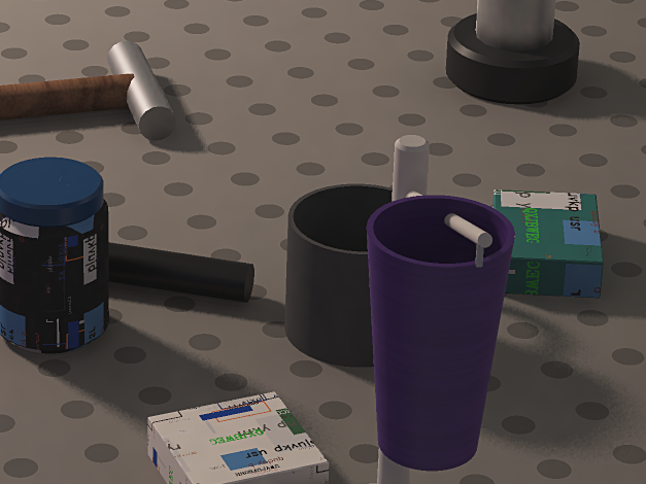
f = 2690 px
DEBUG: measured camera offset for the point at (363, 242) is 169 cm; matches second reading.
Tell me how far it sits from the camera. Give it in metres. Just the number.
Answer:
1.69
